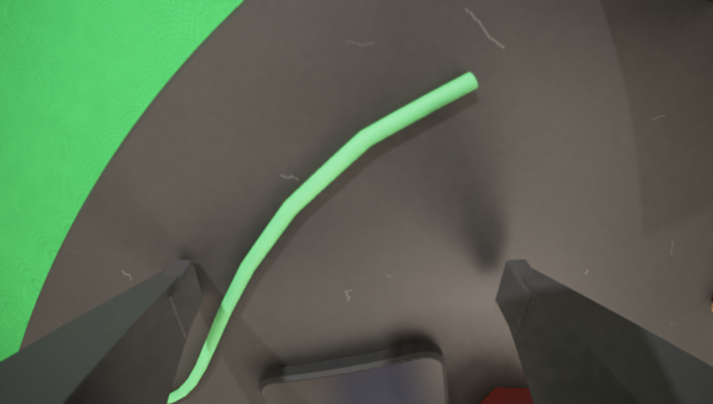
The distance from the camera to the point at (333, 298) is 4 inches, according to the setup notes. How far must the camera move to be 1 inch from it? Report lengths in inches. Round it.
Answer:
It works out to 3 inches.
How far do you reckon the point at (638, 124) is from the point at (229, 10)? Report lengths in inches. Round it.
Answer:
I get 31 inches.
